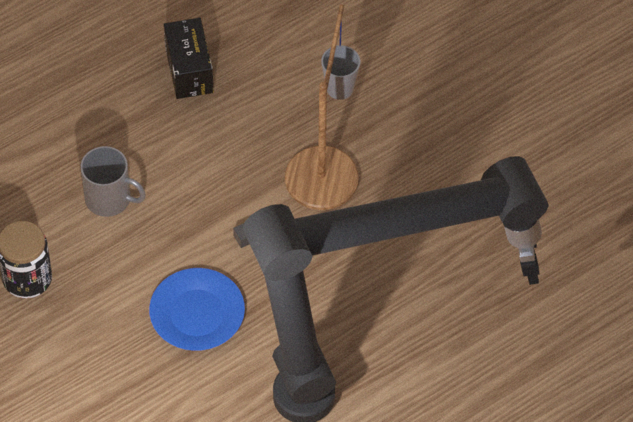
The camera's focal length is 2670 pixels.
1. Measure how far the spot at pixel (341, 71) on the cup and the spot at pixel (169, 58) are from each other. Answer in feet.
1 ft
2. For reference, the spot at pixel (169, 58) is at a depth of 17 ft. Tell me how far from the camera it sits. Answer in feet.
17 ft
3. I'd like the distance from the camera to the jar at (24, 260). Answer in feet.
16 ft
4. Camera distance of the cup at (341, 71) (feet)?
17 ft
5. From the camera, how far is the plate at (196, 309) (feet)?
16 ft
